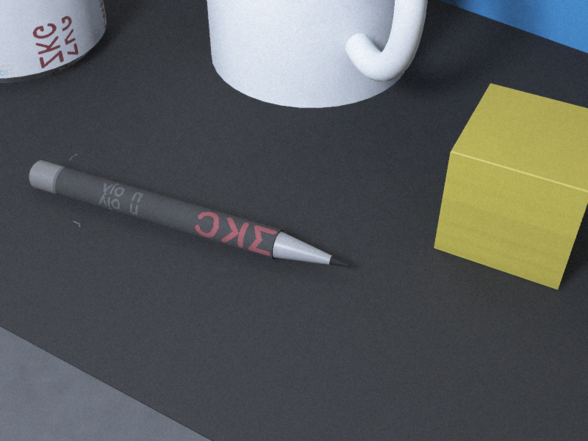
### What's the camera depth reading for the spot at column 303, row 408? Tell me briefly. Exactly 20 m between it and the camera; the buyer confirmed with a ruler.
Roughly 20 centimeters. The 20 m figure must have the wrong number or unit.

